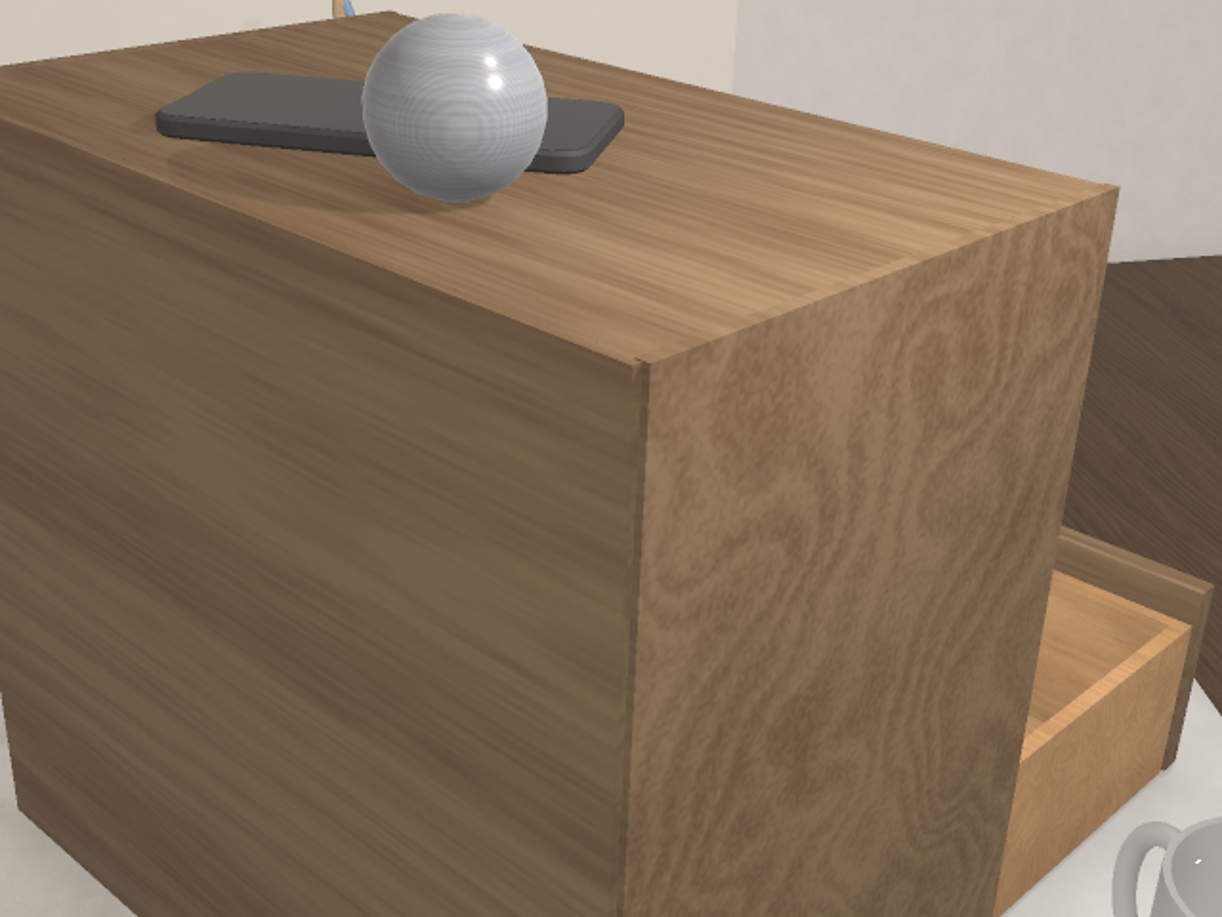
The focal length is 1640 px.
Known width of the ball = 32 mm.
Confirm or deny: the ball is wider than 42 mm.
No.
